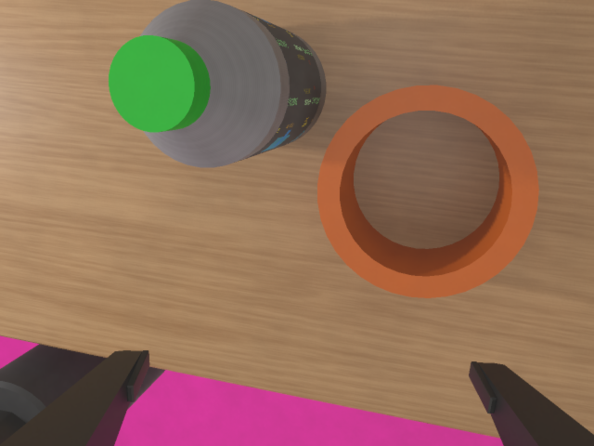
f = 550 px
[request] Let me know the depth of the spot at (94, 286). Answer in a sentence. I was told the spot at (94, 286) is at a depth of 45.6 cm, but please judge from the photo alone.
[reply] That's 35.7 cm.
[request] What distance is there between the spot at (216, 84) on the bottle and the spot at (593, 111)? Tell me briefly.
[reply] Straight line: 19 cm.
